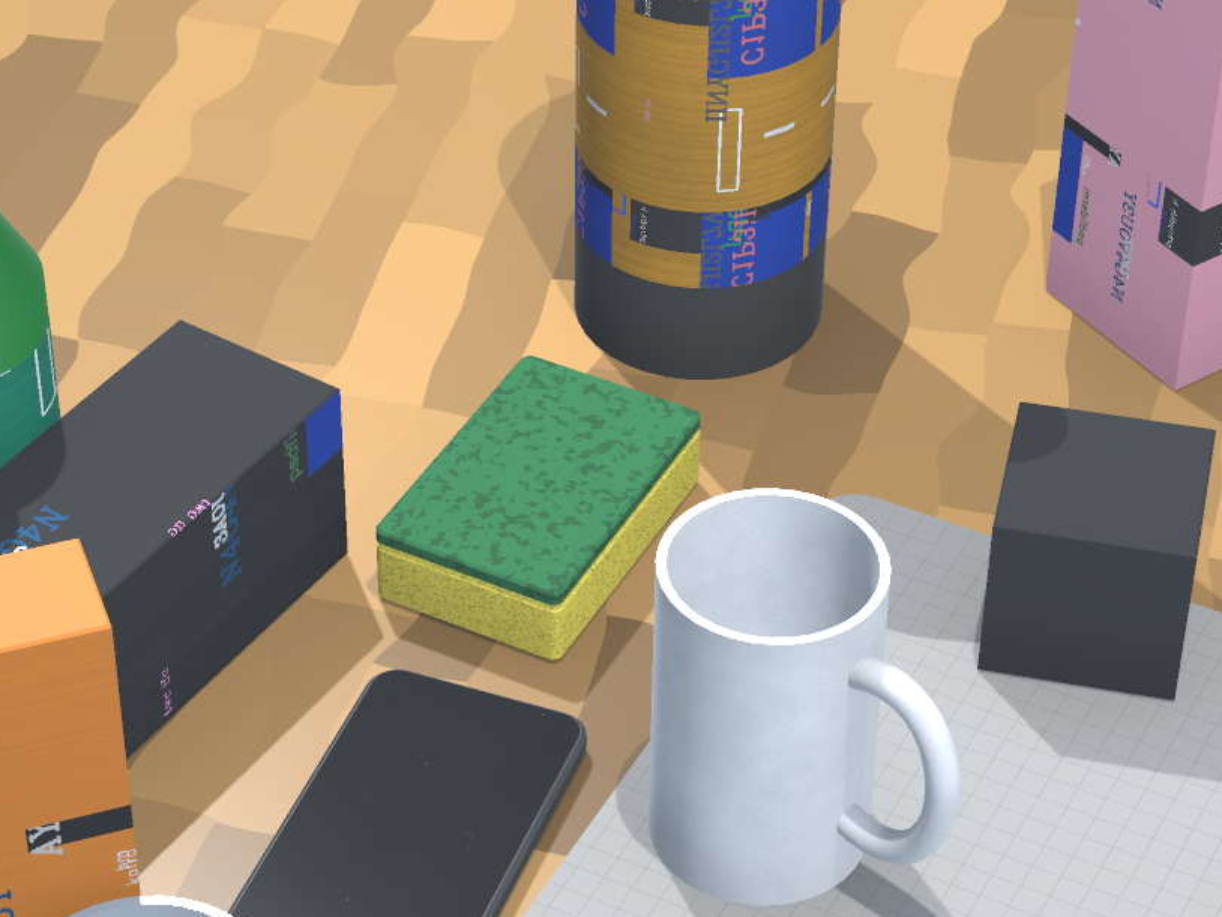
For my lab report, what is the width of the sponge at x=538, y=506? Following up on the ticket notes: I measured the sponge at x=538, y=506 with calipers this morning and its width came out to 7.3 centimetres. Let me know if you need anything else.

7.3 centimetres

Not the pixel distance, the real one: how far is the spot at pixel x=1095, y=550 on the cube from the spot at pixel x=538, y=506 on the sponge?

~18 centimetres

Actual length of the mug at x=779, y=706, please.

~12.2 centimetres

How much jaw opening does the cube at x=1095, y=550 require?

~6.1 centimetres

